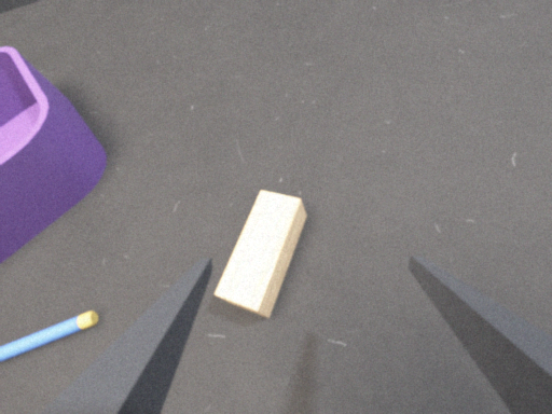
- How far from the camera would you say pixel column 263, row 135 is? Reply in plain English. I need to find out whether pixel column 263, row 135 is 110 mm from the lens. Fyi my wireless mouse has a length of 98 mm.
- Seen from the camera, pixel column 263, row 135 lies at a depth of 257 mm.
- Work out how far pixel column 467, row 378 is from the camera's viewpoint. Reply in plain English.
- Measured from the camera, pixel column 467, row 378 is 149 mm away.
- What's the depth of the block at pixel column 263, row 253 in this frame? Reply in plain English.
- Relative to the camera, the block at pixel column 263, row 253 sits at a depth of 179 mm.
